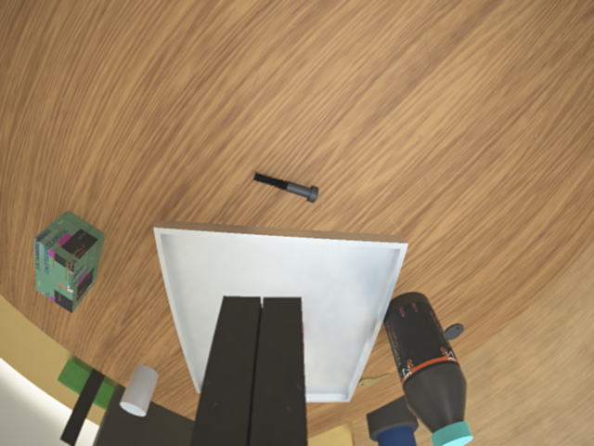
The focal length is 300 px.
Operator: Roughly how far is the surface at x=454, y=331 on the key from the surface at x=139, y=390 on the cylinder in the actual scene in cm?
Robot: 39.8
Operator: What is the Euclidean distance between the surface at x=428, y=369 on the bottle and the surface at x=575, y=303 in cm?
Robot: 52.2
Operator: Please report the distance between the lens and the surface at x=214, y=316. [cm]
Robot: 27.9
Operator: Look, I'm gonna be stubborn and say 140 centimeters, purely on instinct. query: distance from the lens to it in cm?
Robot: 27.9
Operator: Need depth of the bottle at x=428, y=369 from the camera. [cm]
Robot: 19.2
